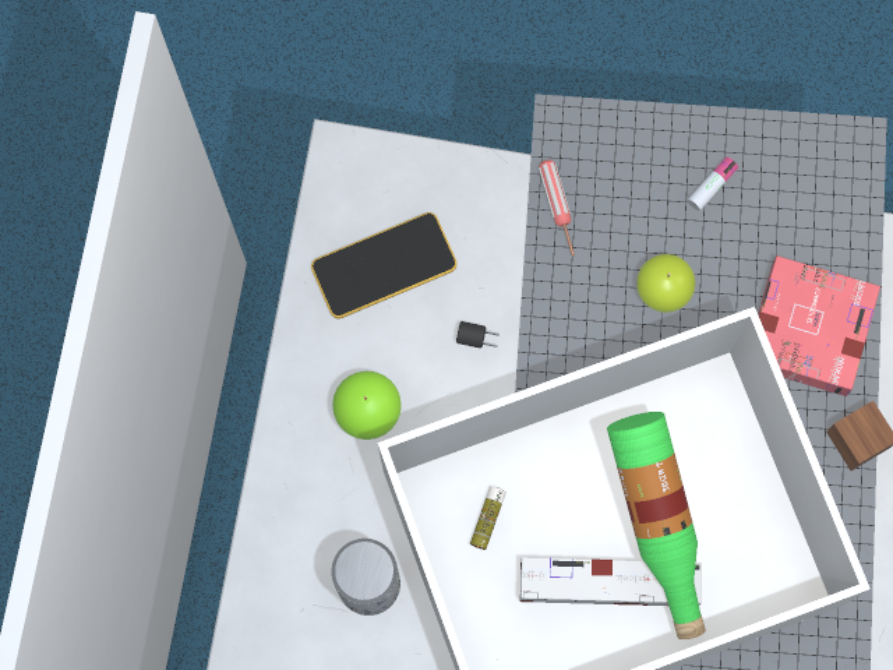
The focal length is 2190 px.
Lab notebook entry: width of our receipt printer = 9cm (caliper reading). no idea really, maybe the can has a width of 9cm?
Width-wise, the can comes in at 7cm.
